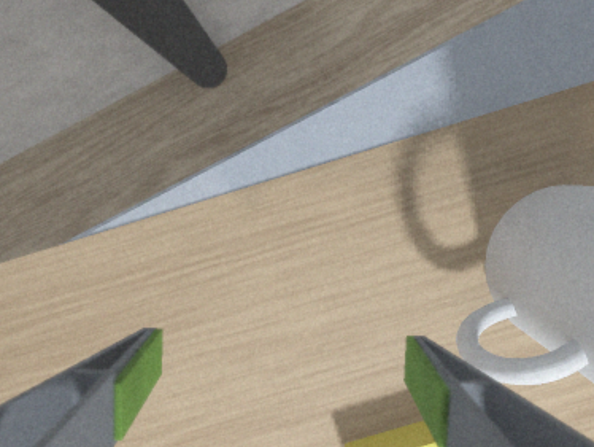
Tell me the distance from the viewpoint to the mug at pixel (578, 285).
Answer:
roughly 19 cm
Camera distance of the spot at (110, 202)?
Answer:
roughly 122.6 cm
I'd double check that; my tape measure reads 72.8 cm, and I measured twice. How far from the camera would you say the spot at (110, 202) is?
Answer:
72.8 cm
